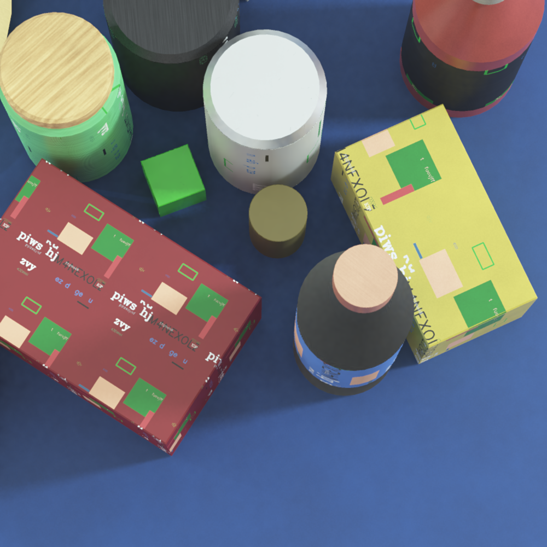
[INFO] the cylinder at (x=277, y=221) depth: 110.9 cm
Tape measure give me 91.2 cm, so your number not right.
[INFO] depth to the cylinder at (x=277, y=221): 91.2 cm
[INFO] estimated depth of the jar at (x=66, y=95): 85 cm
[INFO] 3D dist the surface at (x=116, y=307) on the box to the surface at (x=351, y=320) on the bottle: 13.9 cm
